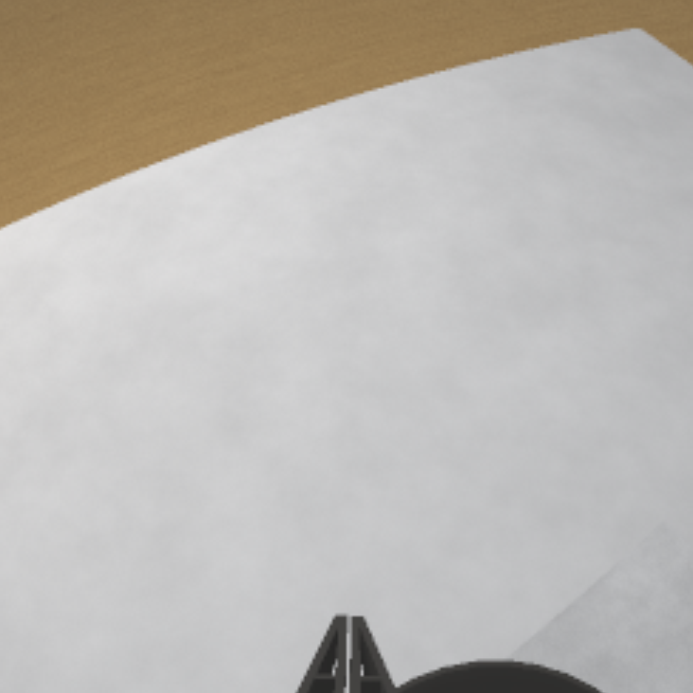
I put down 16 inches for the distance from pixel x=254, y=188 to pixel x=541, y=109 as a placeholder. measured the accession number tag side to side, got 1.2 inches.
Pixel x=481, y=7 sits 101.1 inches from the camera.
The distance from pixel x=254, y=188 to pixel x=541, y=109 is 11.9 inches.
